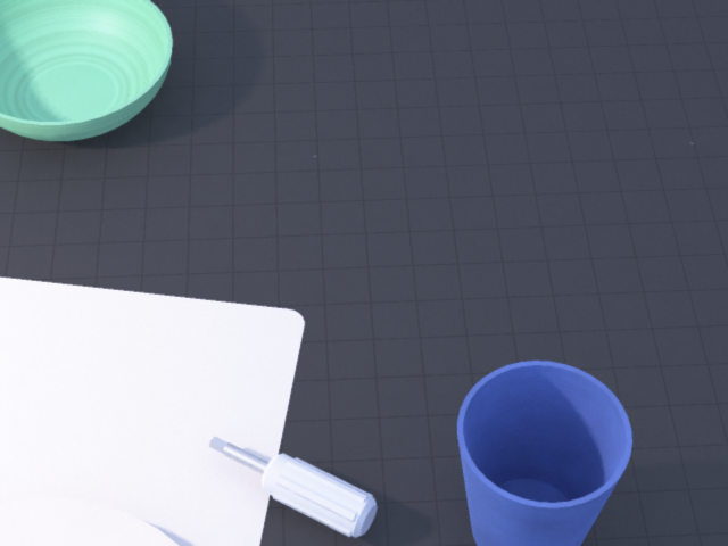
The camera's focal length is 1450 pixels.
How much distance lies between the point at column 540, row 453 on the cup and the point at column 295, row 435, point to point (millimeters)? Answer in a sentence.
Measured in 3D, the distance from the point at column 540, row 453 on the cup to the point at column 295, row 435 is 148 mm.
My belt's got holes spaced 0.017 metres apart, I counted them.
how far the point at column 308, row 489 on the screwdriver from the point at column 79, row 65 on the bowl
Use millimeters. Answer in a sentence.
A straight line from the point at column 308, row 489 on the screwdriver to the point at column 79, row 65 on the bowl would be 414 mm long.
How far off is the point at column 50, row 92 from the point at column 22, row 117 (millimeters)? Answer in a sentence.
The vector from the point at column 22, row 117 to the point at column 50, row 92 has a length of 32 mm.
